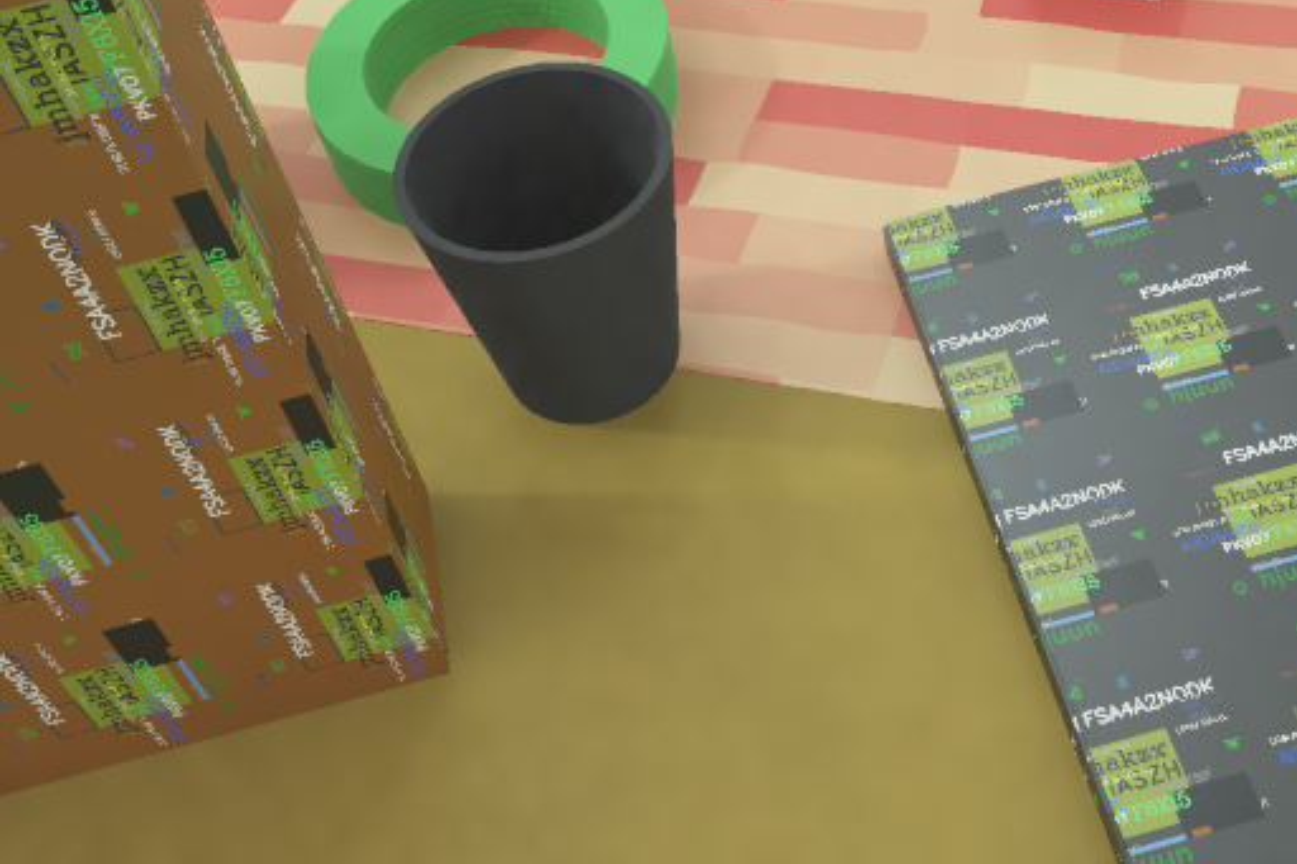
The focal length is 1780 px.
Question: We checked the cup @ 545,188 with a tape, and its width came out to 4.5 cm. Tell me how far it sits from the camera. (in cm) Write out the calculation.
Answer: Real size ≈ 4.5 cm (as stated)
Opposite edges: (457, 306), (671, 170)
Size in the image = √((671 - 457)² + (306 - 170)²) = 254 px
Depth = focal length · real size / size in the image = 1780 · 4.5 / 254 = 31.5 cm
